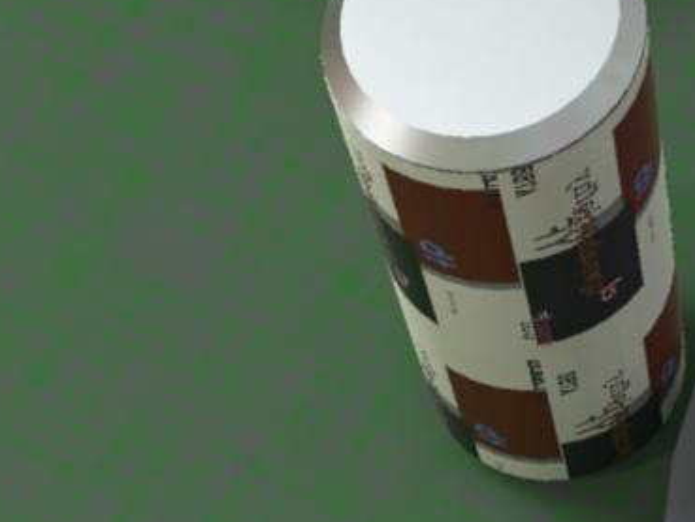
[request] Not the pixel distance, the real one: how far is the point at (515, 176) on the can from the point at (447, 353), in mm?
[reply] 75 mm
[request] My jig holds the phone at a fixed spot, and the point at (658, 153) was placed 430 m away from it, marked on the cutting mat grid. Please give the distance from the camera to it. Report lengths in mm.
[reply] Roughly 430 mm. The 430 m figure must have the wrong number or unit.
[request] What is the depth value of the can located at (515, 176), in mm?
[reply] 394 mm
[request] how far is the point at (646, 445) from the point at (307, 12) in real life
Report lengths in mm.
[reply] 133 mm
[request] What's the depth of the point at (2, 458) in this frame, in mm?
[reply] 530 mm
